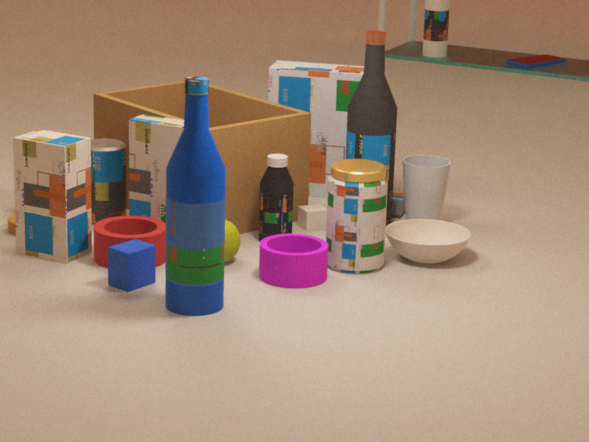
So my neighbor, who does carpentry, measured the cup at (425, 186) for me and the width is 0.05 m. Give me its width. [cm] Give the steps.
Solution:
Real size: about 5.0 cm (given)
There's nothing to calculate: the width is 5.0 cm.
